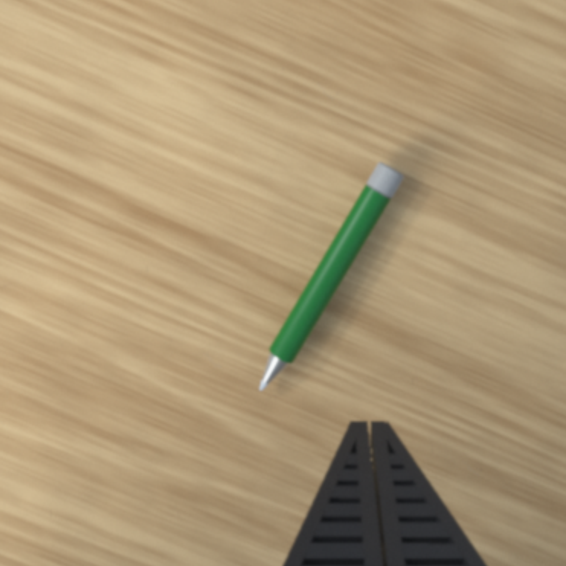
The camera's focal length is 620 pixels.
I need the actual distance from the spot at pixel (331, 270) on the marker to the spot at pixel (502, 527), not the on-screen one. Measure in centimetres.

18.5 cm

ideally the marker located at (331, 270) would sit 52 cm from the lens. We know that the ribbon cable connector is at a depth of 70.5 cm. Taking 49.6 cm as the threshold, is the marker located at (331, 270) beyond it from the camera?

nope

